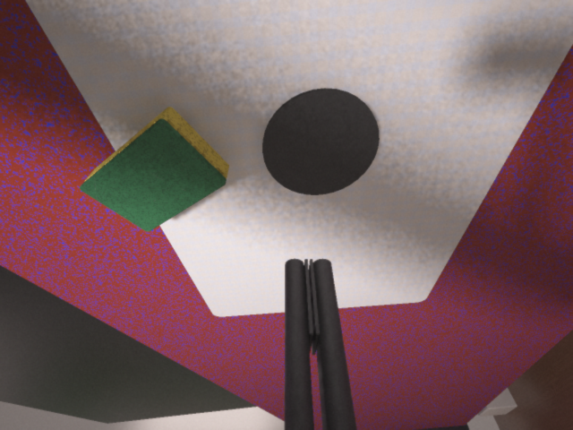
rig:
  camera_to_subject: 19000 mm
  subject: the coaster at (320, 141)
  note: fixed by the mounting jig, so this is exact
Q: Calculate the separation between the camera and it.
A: About 199 mm, going by the photo. Is 19000 mm a typo?
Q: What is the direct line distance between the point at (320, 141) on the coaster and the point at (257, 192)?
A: My estimate is 71 mm.
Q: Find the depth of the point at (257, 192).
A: Depth: 235 mm.
